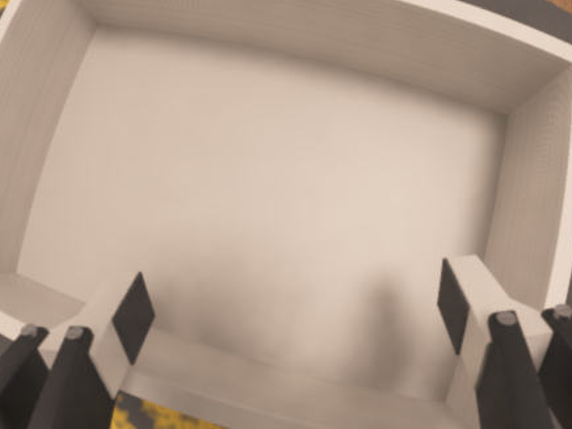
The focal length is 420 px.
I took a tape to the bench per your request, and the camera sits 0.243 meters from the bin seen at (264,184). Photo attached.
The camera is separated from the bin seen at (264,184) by 0.243 meters.
